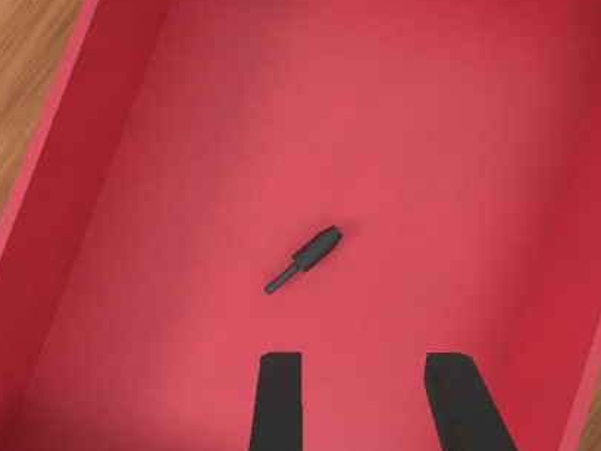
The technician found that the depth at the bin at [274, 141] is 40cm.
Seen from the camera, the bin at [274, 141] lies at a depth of 40cm.
